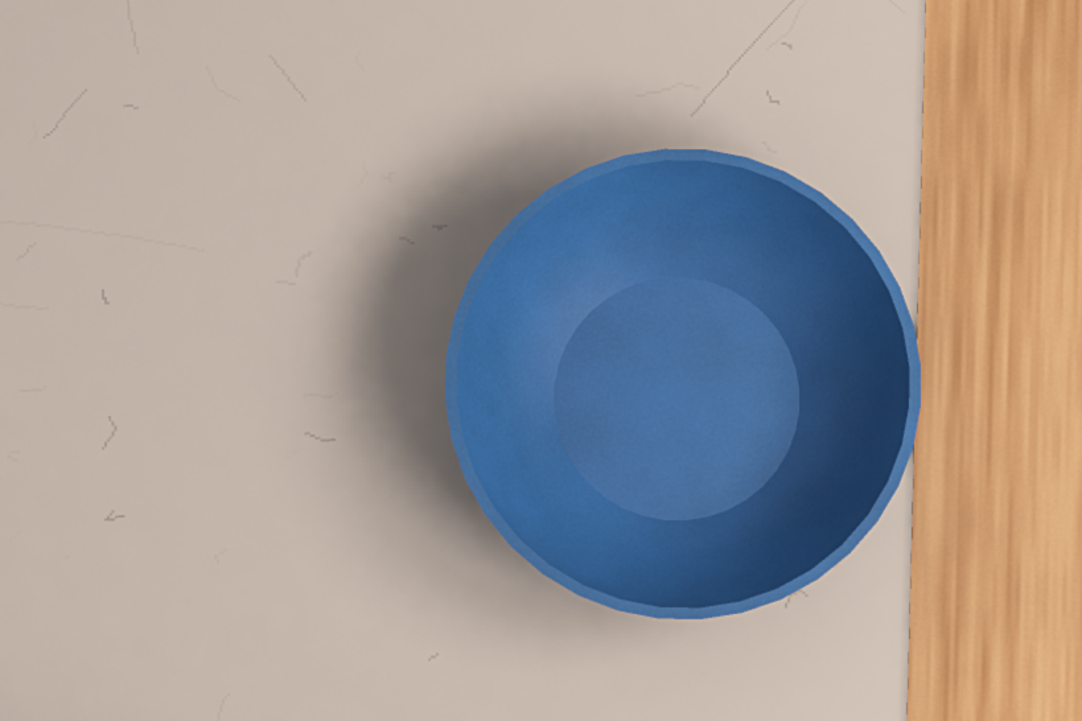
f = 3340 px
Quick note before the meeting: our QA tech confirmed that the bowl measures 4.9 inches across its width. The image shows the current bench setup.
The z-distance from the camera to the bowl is 35.8 inches.
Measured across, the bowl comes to 4.9 inches.
